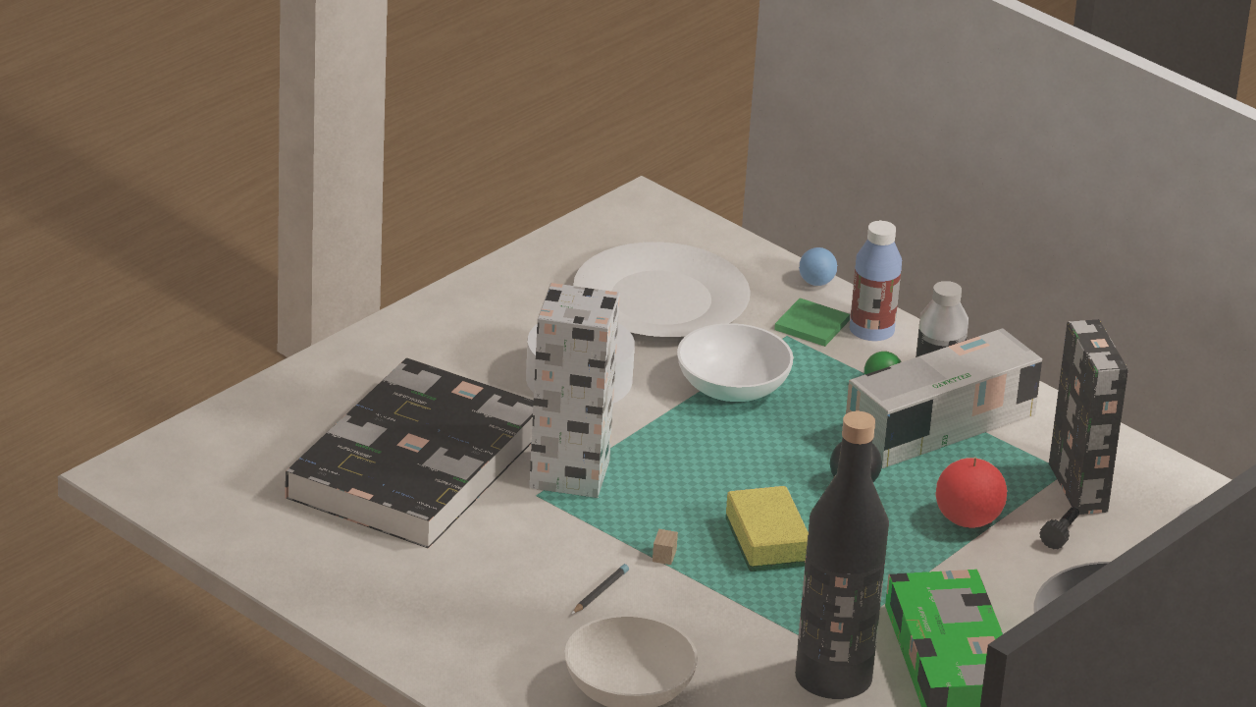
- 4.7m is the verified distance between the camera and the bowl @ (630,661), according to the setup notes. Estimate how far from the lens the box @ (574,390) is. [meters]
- 4.9m
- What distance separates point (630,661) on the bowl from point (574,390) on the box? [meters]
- 0.37m
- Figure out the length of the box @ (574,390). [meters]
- 0.26m
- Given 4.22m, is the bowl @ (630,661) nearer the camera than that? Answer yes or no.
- no
